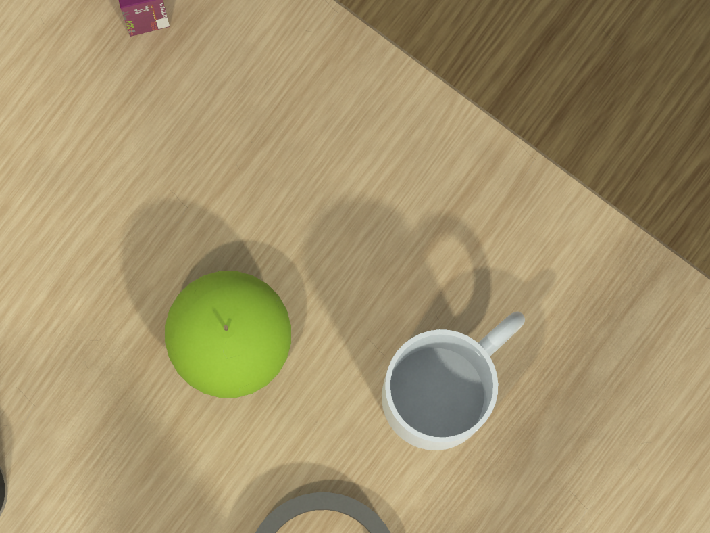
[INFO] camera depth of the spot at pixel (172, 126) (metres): 1.74
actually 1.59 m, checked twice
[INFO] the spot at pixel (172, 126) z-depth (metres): 1.59
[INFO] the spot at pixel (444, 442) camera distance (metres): 1.49
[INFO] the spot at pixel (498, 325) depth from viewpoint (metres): 1.5
